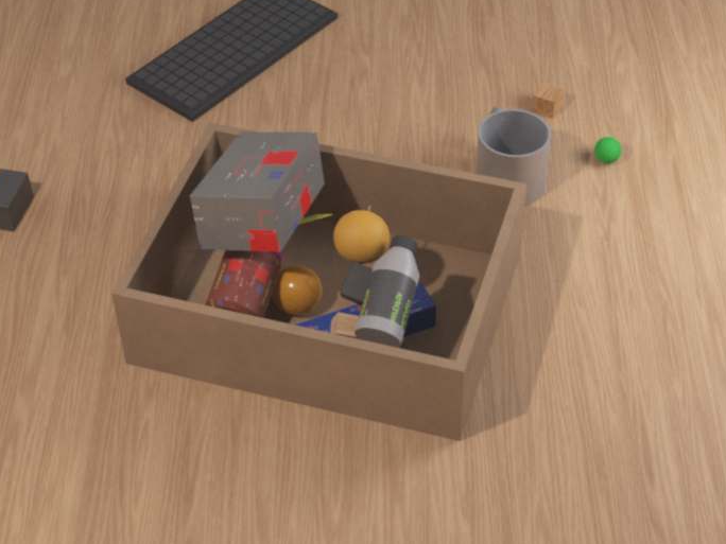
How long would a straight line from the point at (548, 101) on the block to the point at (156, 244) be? Approximately 0.6 m
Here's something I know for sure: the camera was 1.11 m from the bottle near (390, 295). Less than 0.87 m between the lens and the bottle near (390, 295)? No
